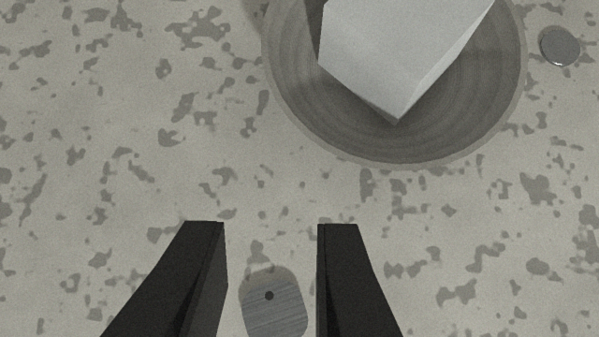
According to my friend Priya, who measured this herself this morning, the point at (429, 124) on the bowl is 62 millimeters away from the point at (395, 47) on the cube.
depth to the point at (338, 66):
243 millimeters
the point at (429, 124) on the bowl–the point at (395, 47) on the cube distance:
62 millimeters
